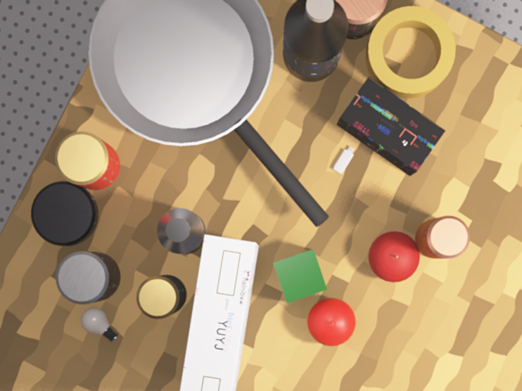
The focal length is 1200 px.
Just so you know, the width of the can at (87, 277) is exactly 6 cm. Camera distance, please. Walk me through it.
True size = 6.0 cm, as given
Edge pixels: (88, 252), (88, 303)
Apparent size = 303 - 252 = 51 px
Distance = focal length × true size / apparent size = 1200 × 6.0 / 51 = 141.2 cm
